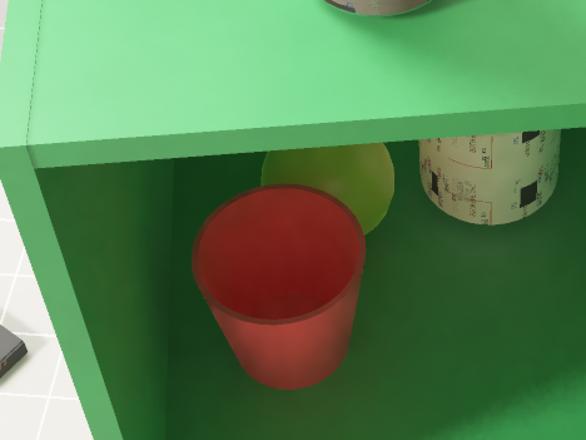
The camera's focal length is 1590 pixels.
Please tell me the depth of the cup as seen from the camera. About 0.813 m.
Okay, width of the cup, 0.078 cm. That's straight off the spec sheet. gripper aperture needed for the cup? It looks closer to 0.078 m, so I'd double-check that 0.078 cm.
